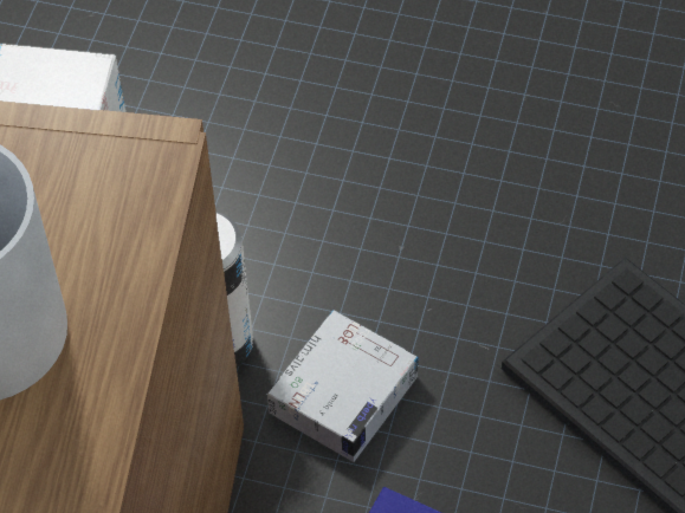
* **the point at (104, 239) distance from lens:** 95.4 centimetres
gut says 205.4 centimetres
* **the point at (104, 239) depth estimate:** 95.4 centimetres
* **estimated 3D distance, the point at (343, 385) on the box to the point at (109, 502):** 40.3 centimetres
